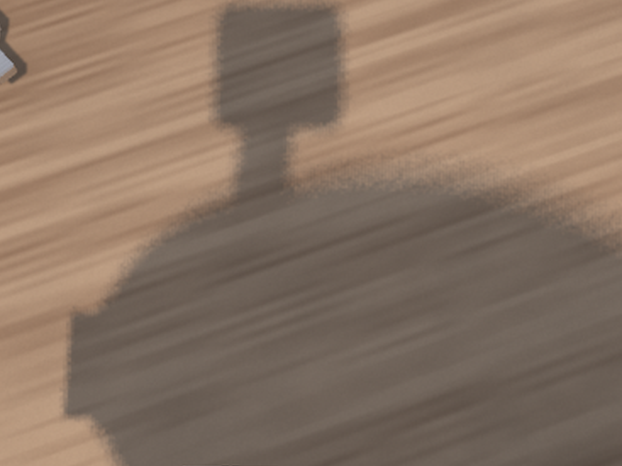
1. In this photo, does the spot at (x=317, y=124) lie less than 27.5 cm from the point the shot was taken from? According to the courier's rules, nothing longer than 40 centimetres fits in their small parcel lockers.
Yes.
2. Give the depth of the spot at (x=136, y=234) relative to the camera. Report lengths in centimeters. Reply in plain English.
Looks like 20 cm.
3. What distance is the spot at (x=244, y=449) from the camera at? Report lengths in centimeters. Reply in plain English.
Roughly 18.3 cm from the viewpoint.
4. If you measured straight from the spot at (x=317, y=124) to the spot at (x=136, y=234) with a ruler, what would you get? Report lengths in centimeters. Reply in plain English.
I get 6.1 cm.
